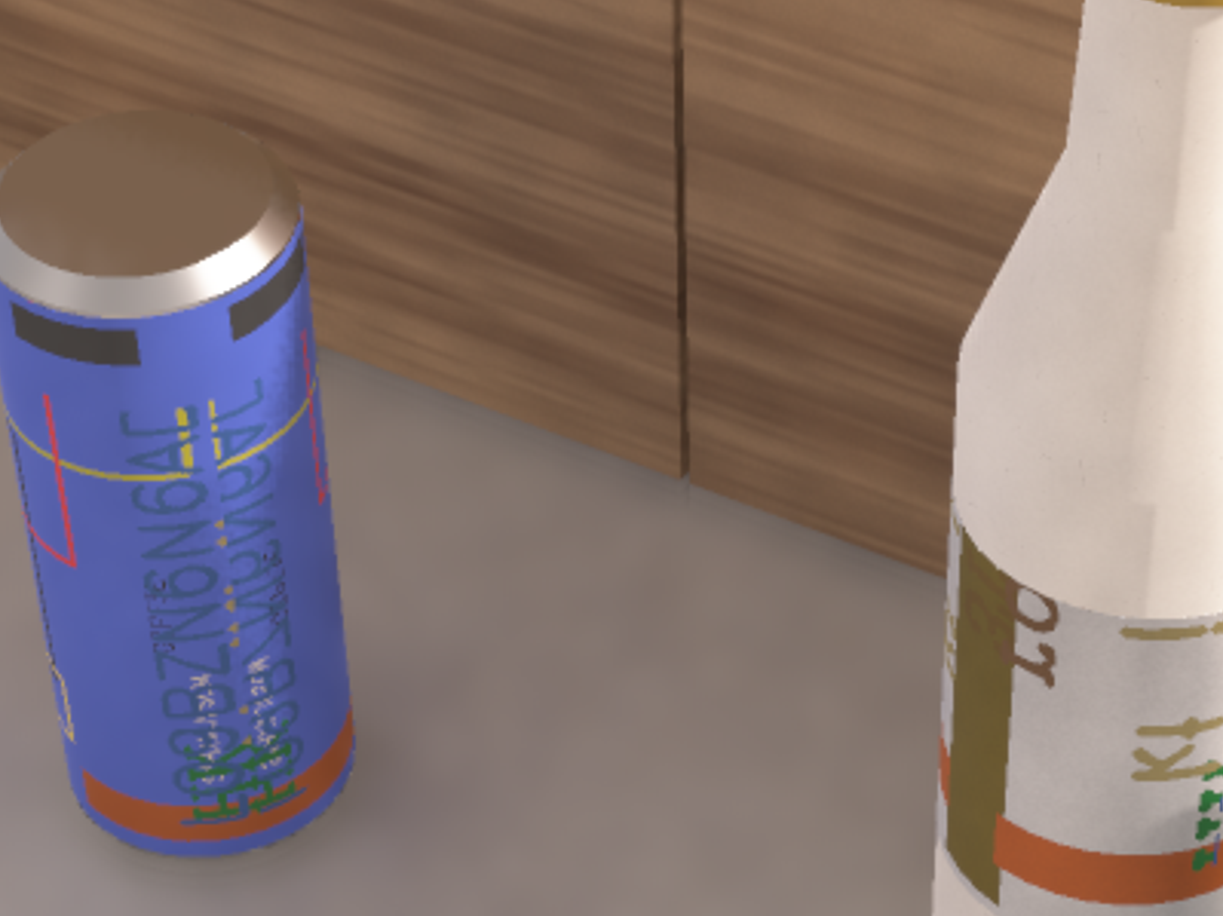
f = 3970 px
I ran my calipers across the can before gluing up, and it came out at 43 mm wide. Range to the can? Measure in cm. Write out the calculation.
Real size ~ 4.3 cm (from the question)
Endpoints: (23, 506), (326, 463)
Apparent size = sqrt((326 - 23)**2 + (506 - 463)**2) = 306 px
Depth = focal length * real size / apparent size = 3970 * 4.3 / 306 = 55.8 cm
